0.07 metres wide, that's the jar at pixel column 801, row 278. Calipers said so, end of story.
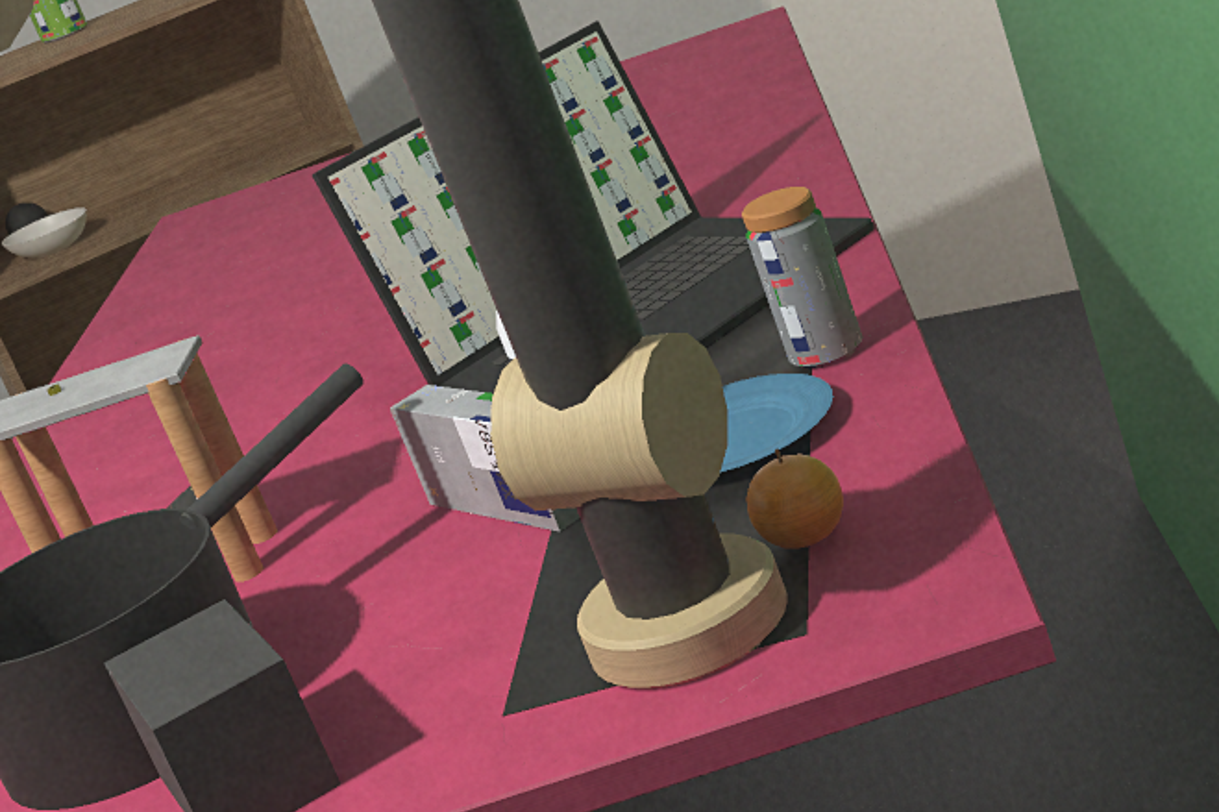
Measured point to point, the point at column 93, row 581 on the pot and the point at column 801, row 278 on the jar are 0.65 metres apart.
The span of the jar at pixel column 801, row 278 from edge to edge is 0.07 metres.
